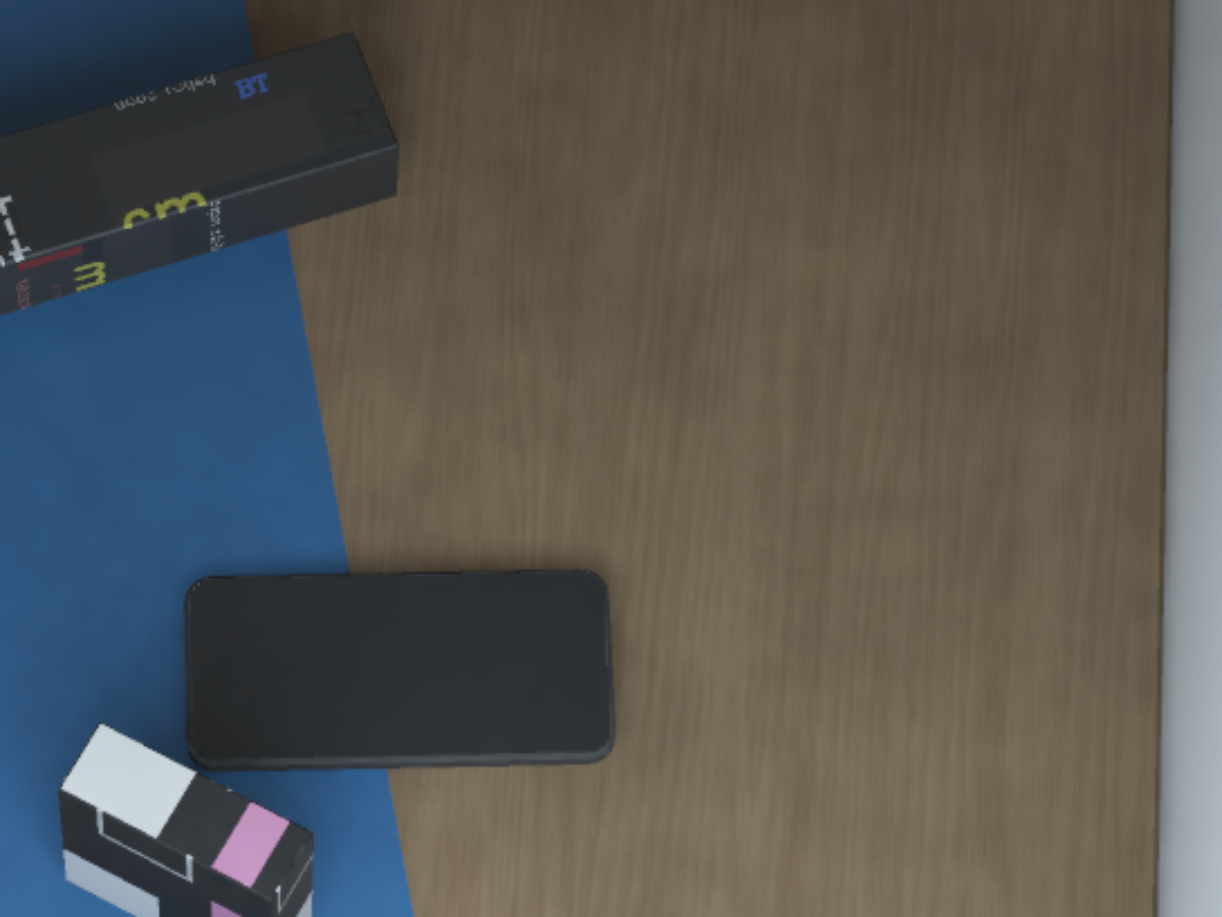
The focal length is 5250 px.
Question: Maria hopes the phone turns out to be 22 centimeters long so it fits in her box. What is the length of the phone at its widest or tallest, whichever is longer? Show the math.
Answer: Depth ≈ 173.8 cm
Edges: (187, 674), (611, 666)
Apparent size = √((611 − 187)² + (674 − 666)²) = 424 px
True size = depth × apparent size ÷ focal length = 173.8 × 424 ÷ 5250 = 14.0 cm
